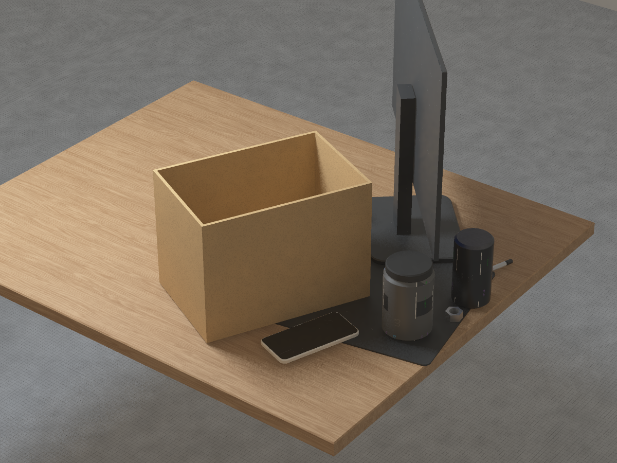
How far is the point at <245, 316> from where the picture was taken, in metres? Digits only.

2.66

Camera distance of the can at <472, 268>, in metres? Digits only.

2.69

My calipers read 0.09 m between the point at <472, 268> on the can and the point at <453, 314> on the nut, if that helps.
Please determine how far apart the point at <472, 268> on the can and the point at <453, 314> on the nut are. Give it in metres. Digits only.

0.09

